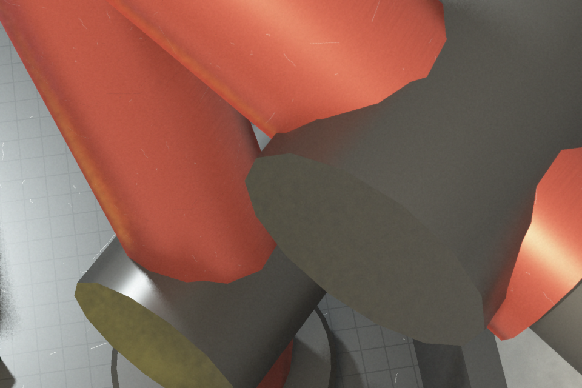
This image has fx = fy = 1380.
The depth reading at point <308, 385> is 86.6 cm.
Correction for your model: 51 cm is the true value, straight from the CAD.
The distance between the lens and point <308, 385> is 51 cm.
